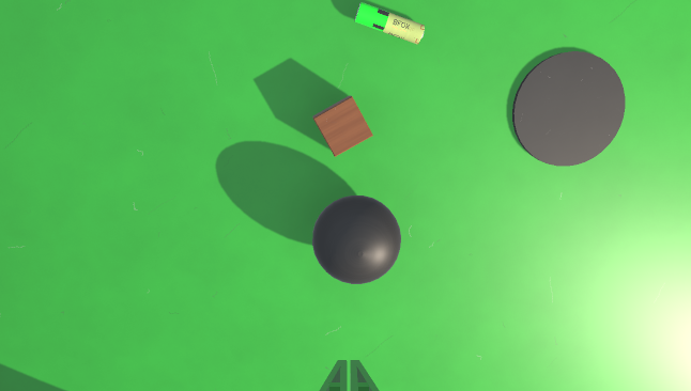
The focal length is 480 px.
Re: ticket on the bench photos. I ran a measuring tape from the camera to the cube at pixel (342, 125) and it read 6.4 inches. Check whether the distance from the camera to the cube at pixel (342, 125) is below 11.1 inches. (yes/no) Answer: yes
